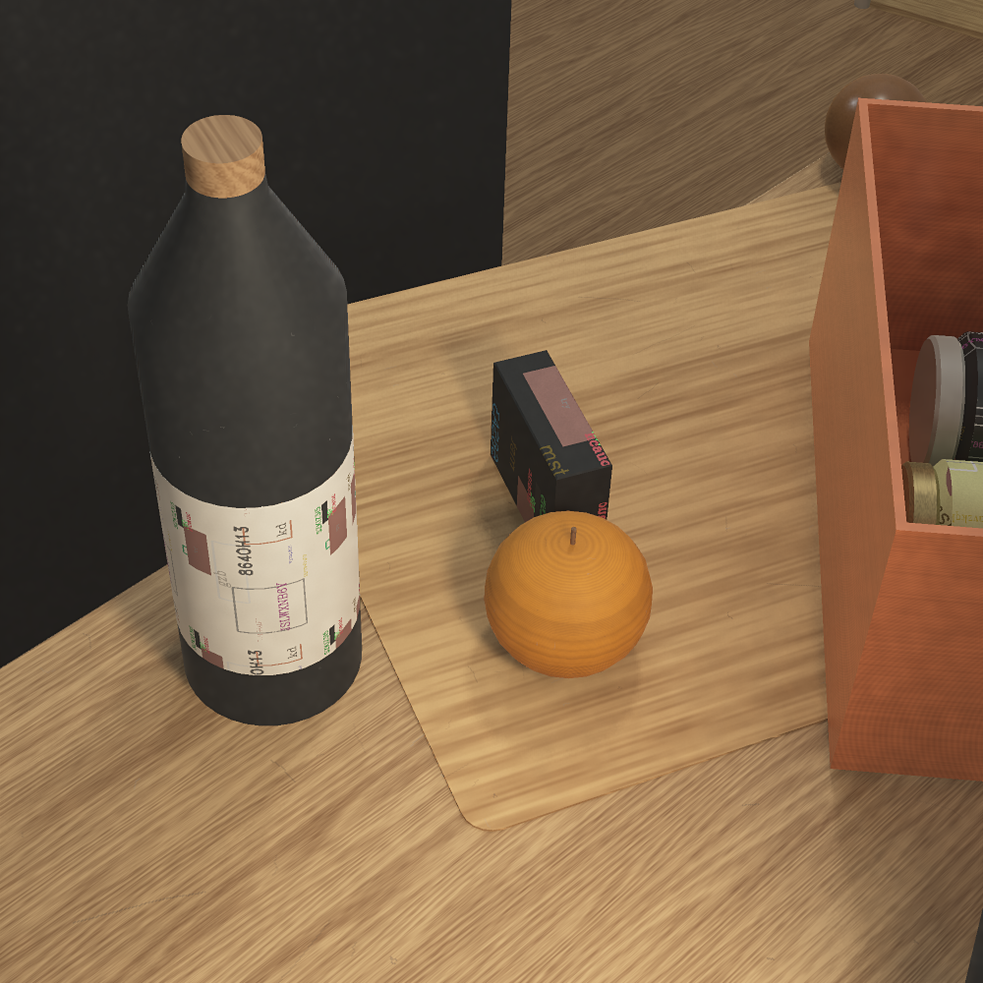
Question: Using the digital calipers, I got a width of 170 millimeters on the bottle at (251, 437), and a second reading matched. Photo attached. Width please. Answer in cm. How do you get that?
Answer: Actual size ≈ 17.0 cm (your figure)
There's nothing to calculate: the width is 17.0 cm.
